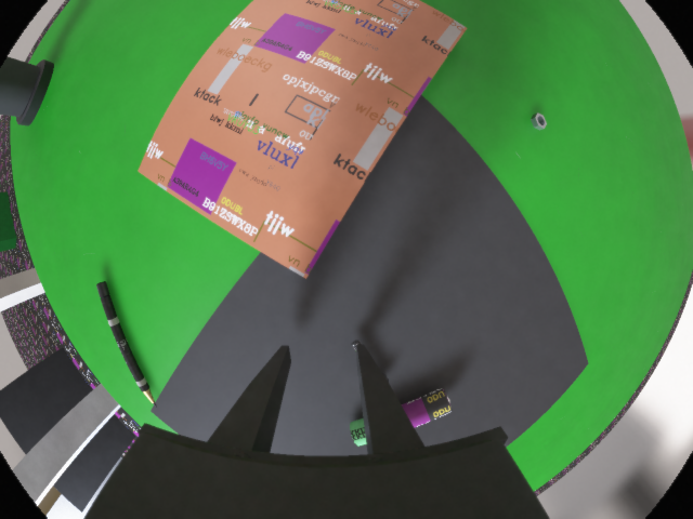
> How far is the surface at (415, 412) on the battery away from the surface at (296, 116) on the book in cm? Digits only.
17.4
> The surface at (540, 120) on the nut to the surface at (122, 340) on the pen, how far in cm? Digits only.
33
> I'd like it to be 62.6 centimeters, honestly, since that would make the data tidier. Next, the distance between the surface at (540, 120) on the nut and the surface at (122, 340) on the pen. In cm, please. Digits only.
33
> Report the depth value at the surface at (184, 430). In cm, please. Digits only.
14.9
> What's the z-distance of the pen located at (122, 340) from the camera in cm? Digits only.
12.4
